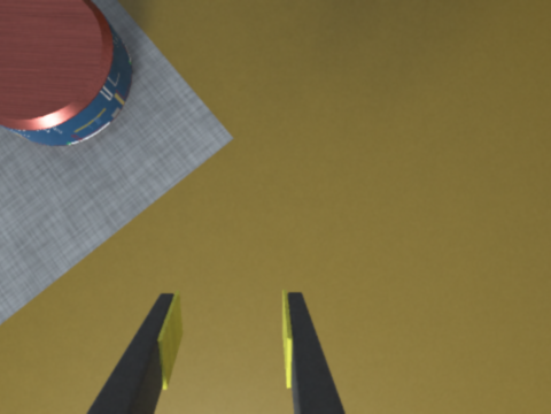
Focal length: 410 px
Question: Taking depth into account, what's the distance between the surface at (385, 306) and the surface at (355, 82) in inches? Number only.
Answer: 5.1

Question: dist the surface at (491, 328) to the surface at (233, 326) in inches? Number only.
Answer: 5.4

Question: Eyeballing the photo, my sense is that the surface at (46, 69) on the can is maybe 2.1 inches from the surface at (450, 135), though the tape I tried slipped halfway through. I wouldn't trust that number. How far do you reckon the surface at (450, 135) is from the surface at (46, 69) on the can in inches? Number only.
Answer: 8.8

